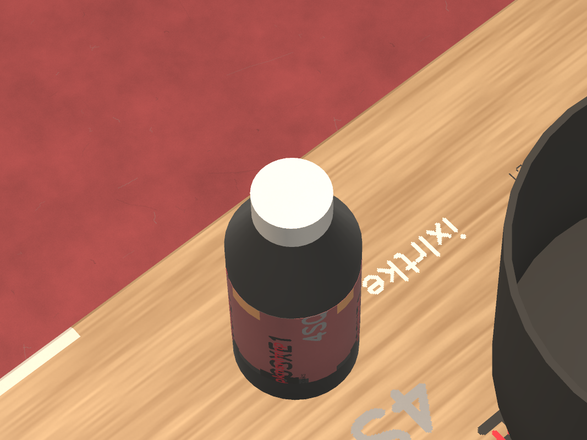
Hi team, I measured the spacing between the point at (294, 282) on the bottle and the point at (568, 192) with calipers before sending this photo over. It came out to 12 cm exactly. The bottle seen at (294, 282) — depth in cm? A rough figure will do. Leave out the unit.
62

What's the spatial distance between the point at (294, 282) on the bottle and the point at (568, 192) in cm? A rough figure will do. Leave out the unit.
12

